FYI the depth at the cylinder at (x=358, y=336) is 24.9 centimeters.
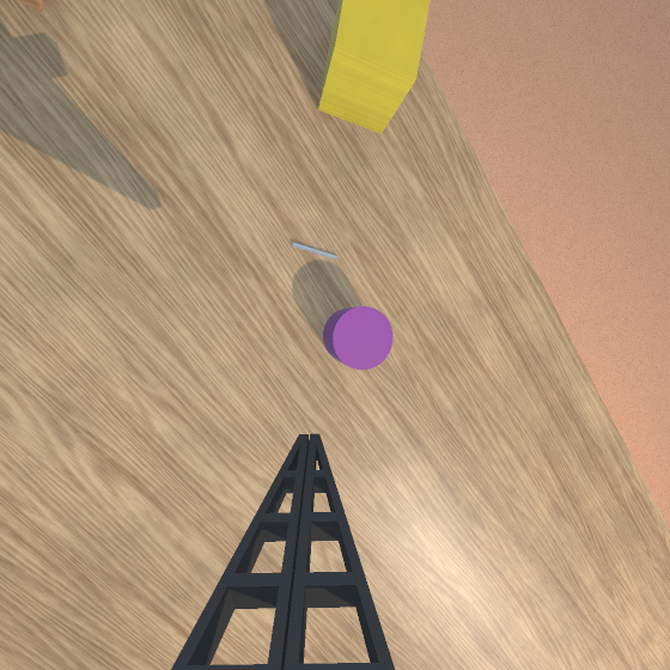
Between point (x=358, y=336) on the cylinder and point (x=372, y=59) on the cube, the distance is 21.6 centimeters.
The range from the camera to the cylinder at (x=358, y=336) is 24.9 centimeters.
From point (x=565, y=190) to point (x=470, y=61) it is 98.1 centimeters.
